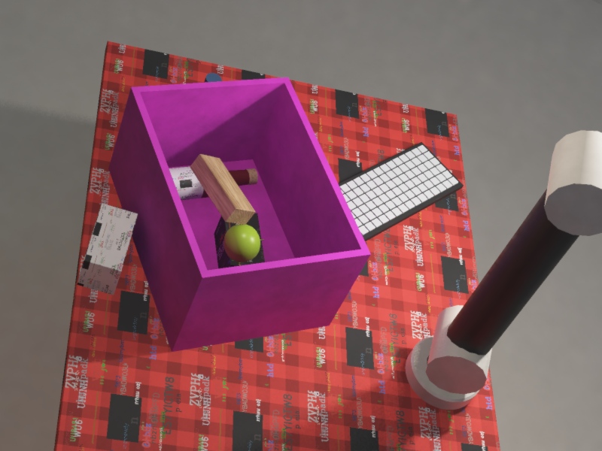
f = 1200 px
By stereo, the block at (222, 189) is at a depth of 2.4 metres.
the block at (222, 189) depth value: 2.4 metres
